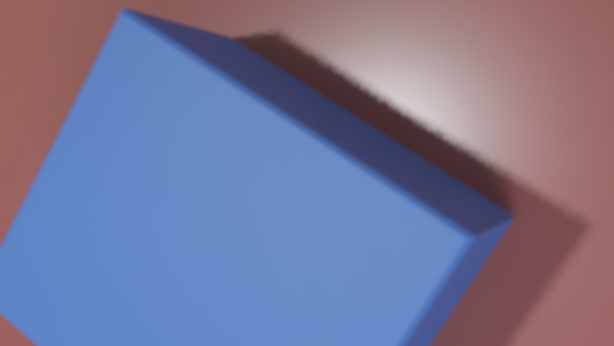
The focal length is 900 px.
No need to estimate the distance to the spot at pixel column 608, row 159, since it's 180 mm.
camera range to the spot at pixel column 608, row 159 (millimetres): 180
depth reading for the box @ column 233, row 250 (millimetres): 154
